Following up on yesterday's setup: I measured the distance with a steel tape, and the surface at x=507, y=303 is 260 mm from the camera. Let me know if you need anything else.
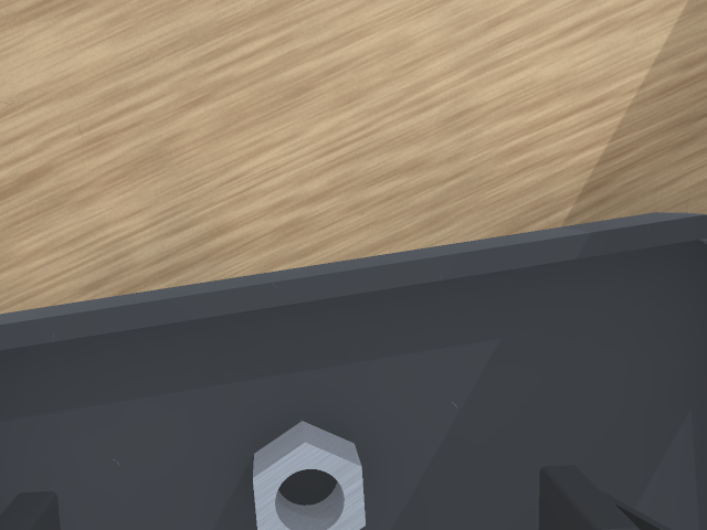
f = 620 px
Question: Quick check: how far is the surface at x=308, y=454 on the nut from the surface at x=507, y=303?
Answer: 101 mm

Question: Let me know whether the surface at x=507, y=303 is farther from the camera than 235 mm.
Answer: yes

